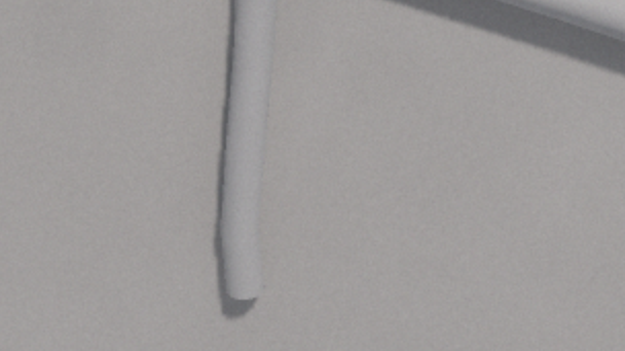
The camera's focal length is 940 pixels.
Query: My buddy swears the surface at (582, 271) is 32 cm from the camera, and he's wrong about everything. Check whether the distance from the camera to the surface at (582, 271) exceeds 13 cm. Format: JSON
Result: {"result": true}
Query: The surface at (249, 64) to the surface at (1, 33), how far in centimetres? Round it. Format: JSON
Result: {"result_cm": 4}
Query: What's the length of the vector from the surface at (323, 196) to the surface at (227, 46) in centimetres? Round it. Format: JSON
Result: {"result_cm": 3}
